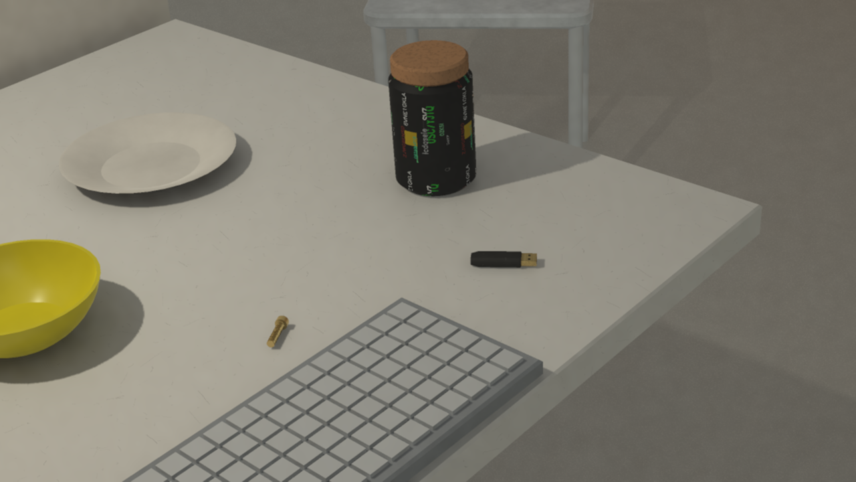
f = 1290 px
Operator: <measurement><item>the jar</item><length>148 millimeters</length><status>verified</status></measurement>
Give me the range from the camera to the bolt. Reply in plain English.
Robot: 1062 millimeters.
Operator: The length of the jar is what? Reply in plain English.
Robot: Based on your figure, 148 millimeters.
